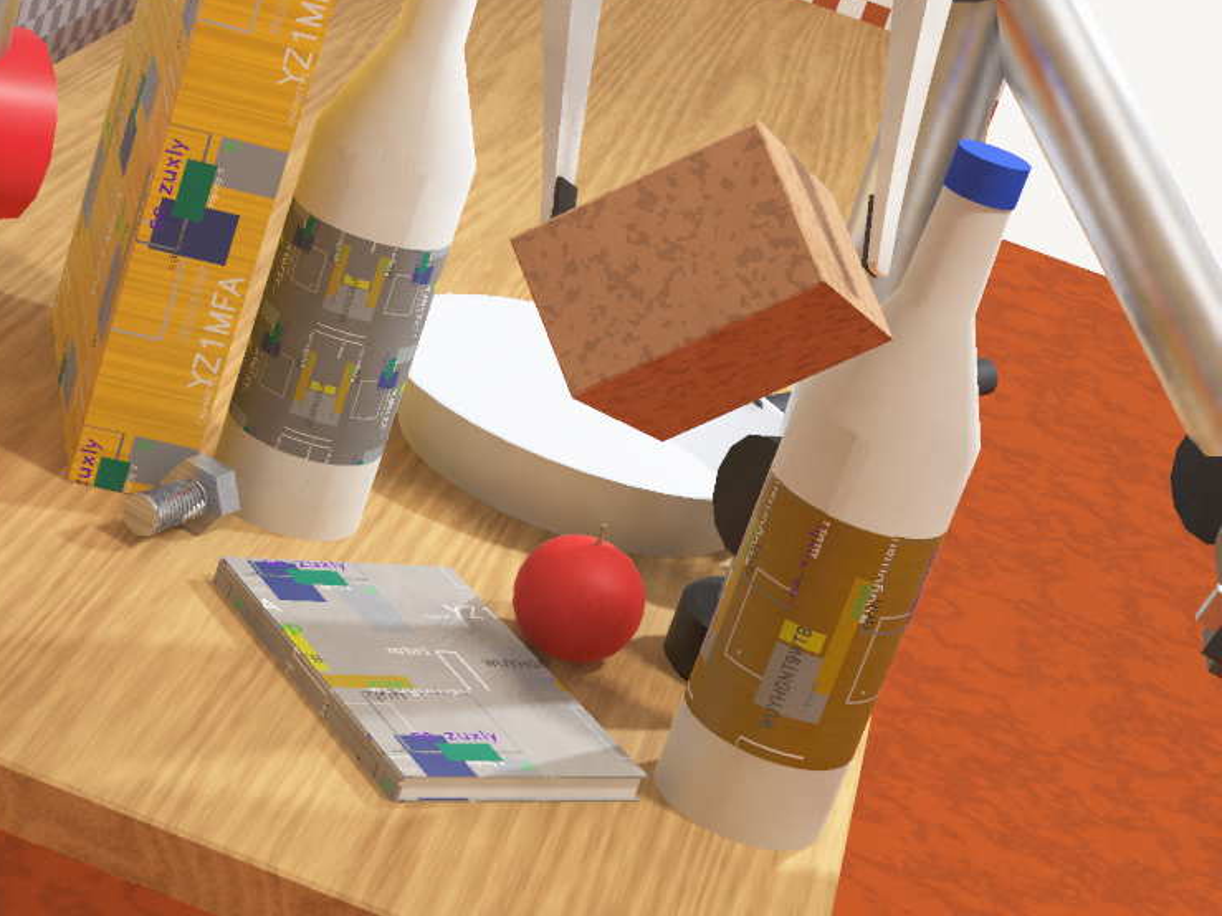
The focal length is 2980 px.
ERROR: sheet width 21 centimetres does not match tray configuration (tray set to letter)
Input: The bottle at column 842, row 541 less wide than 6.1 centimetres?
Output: No
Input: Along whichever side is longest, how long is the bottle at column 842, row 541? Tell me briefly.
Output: around 30.5 centimetres
